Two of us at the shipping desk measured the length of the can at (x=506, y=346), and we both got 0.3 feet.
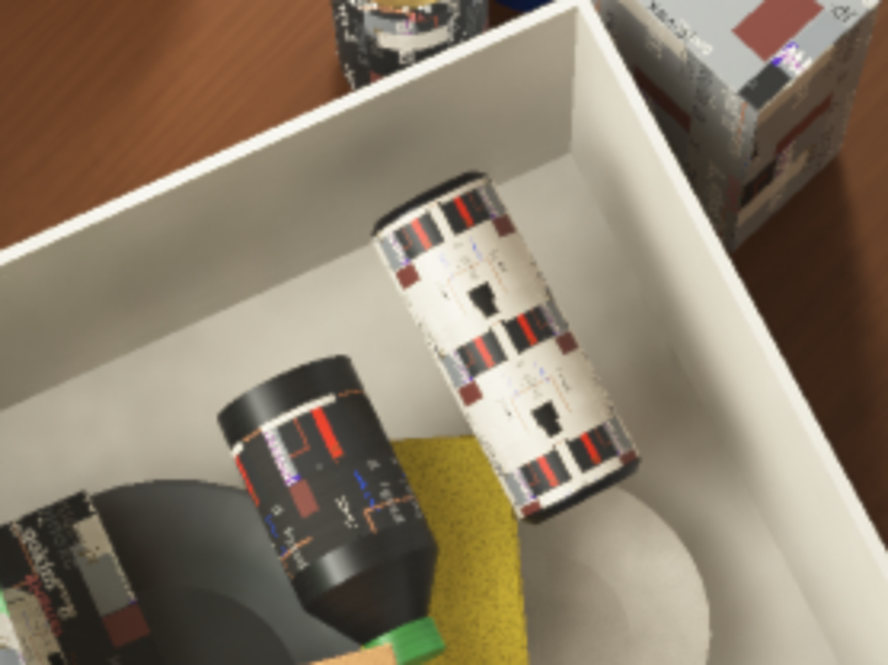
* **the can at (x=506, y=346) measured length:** 0.3 feet
